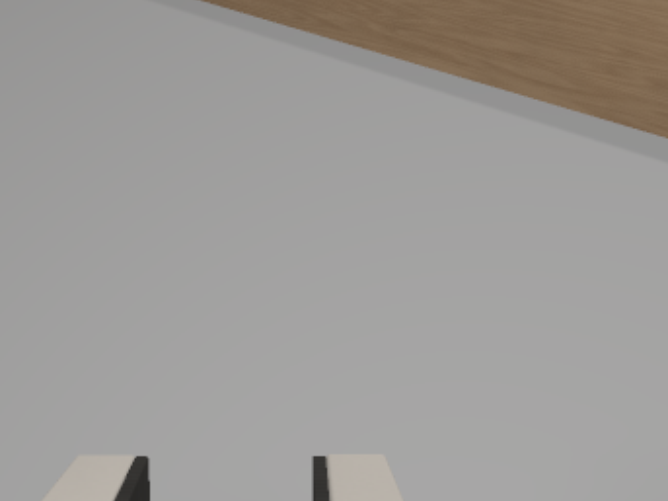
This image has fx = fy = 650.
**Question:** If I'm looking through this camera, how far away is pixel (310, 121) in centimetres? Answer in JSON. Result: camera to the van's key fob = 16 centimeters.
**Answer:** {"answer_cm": 33.9}

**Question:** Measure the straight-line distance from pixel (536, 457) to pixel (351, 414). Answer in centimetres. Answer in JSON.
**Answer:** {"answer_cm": 6}

